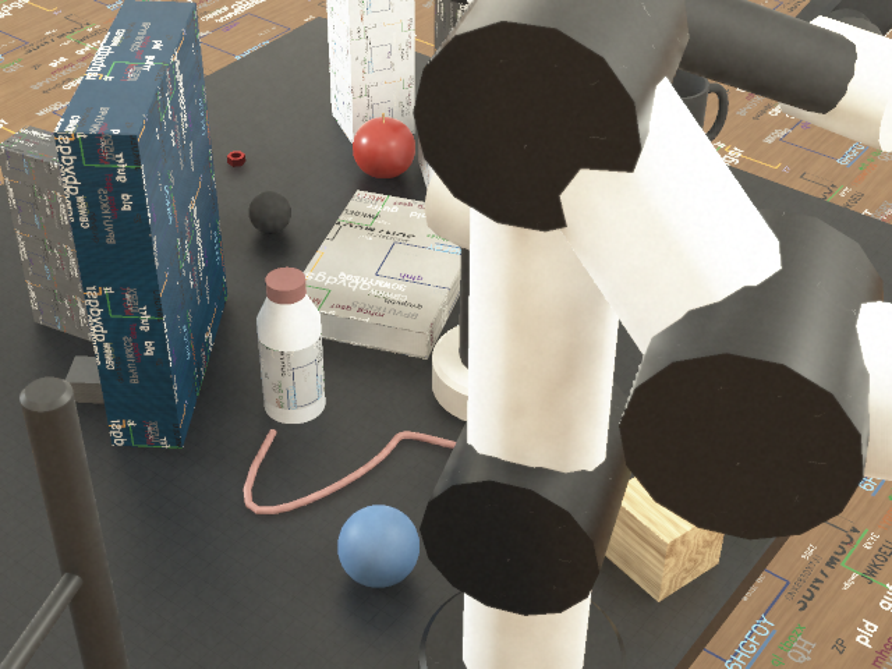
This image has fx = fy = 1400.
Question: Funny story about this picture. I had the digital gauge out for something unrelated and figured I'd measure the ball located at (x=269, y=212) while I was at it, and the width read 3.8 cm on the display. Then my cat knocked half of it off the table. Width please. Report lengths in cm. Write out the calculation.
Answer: Real span = 3.8 cm (as stated)
So the width is 3.8 cm.
